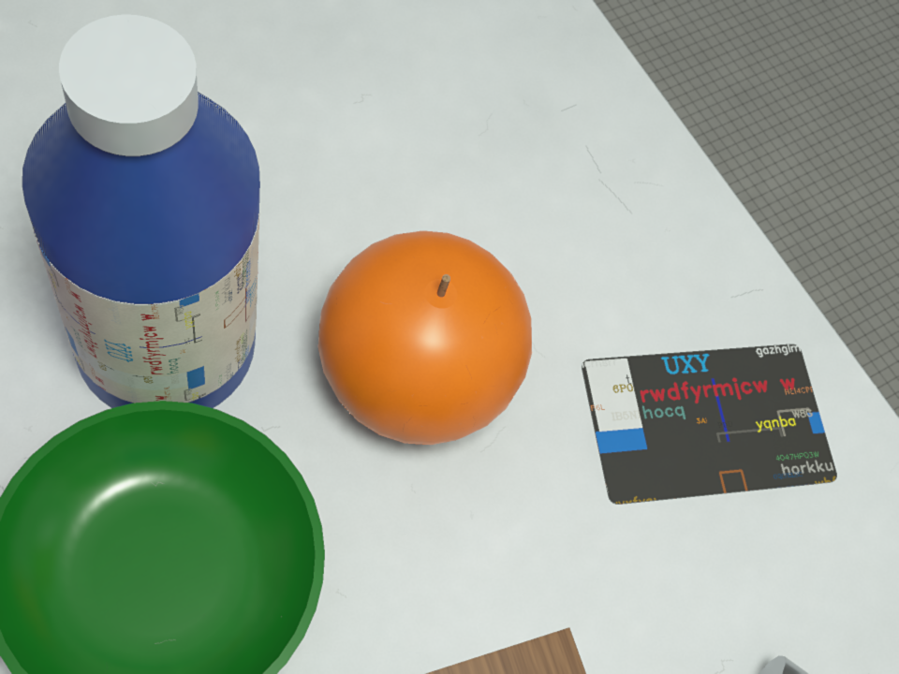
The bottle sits 28.1 cm from the camera.
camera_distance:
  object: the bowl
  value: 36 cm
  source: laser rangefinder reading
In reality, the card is 5.4 cm wide.
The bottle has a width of 5.7 cm.
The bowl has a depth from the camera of 36 cm.
